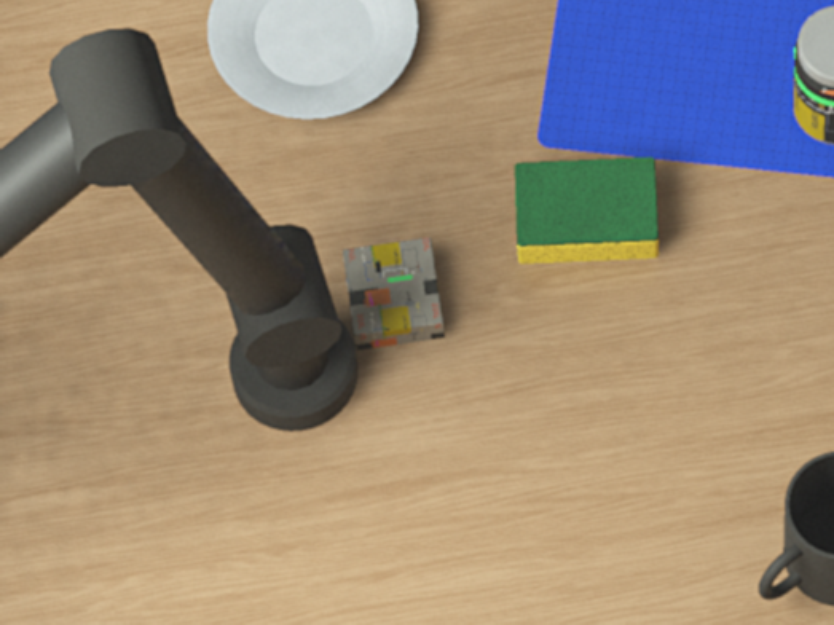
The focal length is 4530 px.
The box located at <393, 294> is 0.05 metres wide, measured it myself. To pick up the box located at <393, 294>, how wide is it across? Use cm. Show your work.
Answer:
Real span = 5.0 cm (from the question)
So the width is 5.0 cm.
